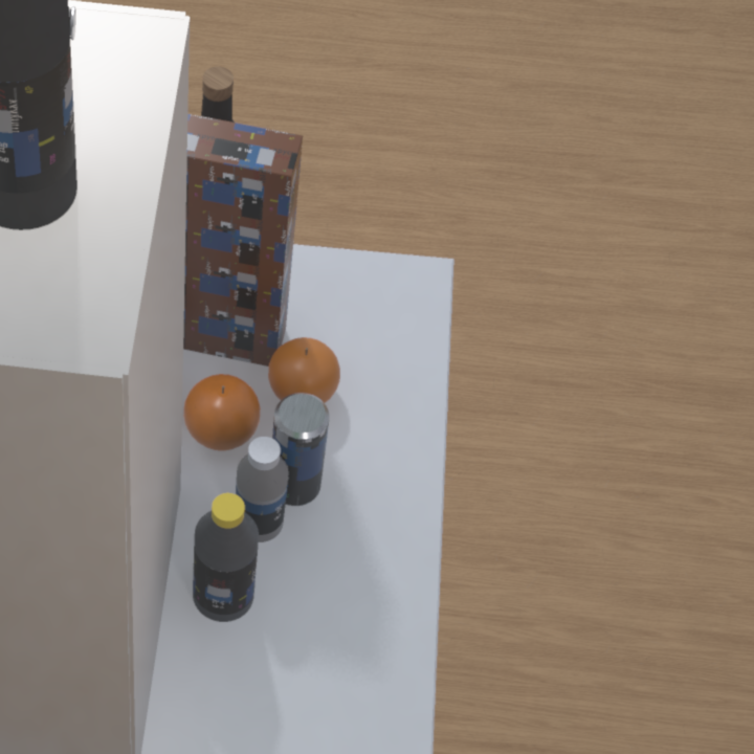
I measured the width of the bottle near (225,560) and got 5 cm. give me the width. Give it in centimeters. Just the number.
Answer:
5
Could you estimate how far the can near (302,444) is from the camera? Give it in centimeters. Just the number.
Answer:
169
